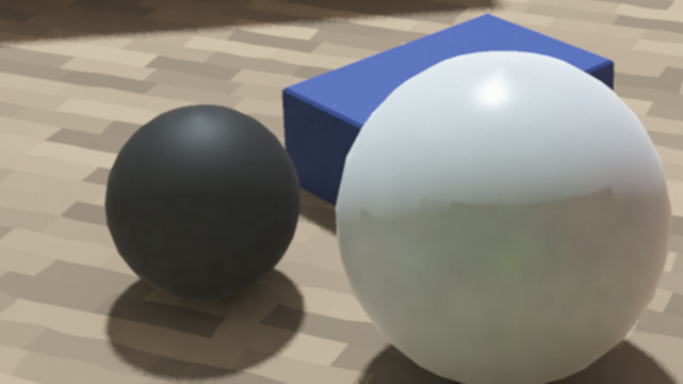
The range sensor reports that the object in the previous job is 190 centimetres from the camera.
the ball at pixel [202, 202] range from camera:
33 centimetres
